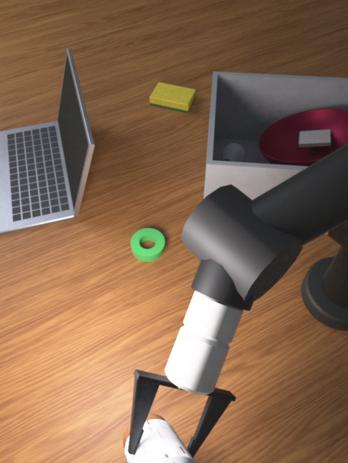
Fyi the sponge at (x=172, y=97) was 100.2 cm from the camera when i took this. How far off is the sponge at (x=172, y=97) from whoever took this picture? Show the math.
Depth ≈ 100.2 cm (as stated)
Answer: 100.2 cm
